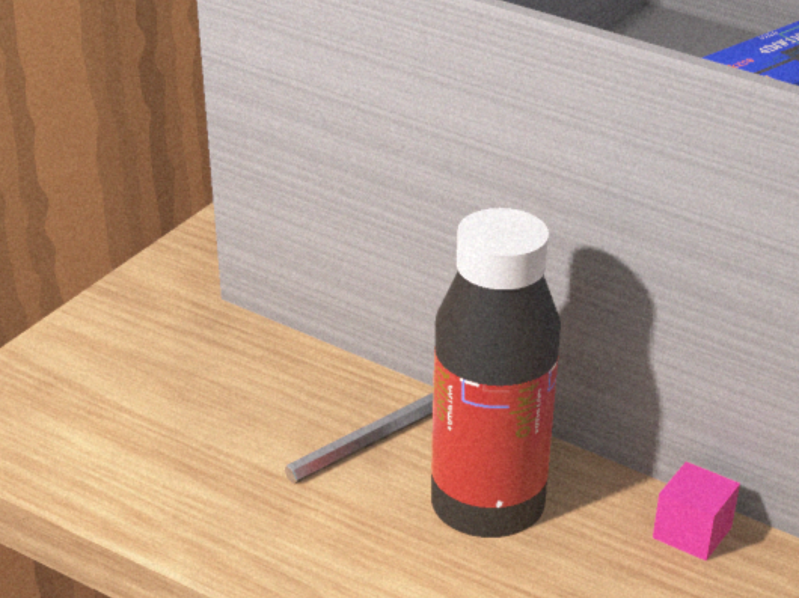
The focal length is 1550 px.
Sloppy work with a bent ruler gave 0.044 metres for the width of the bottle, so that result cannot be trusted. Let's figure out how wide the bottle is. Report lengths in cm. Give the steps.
Distance ~ 53.5 cm
Endpoints: (434, 368), (556, 377)
Size in pixels = sqrt((556 - 434)**2 + (377 - 368)**2) = 122 px
Real size = distance * size in pixels / focal length = 53.5 * 122 / 1550 = 4.2 cm
